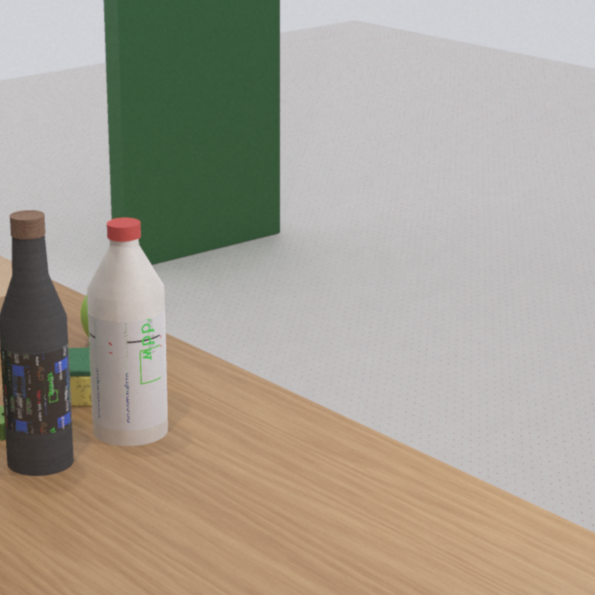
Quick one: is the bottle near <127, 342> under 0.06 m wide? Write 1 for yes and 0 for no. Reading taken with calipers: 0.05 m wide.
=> 1
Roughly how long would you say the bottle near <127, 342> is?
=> Around 0.15 m
